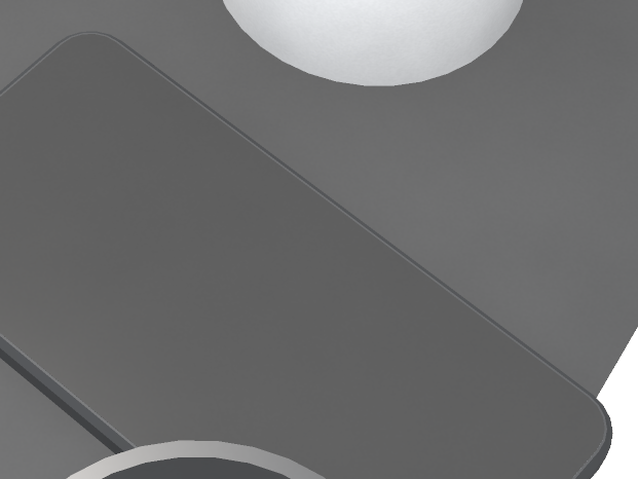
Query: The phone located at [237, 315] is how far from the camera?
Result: 42.8 centimeters.
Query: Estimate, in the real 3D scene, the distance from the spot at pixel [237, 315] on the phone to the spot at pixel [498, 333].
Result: 5.5 centimeters or so.
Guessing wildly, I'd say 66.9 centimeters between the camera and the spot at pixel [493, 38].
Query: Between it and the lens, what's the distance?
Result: 47.5 centimeters or so.
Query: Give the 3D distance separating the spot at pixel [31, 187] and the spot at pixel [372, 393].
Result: Close to 8.7 centimeters.
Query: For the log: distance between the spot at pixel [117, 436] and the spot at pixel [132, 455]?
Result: About 7.7 centimeters apart.
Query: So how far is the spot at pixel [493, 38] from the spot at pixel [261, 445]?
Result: I'd say 11.9 centimeters.
